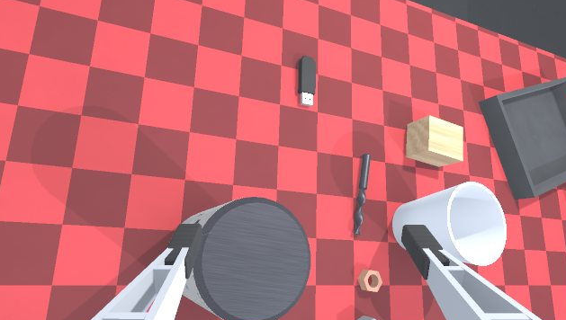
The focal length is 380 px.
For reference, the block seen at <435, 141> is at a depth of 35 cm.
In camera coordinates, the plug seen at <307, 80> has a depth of 33.2 cm.
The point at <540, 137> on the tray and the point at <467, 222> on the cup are 21.8 cm apart.
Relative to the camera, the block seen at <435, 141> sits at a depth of 35 cm.
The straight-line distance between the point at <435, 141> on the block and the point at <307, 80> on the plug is 13 cm.
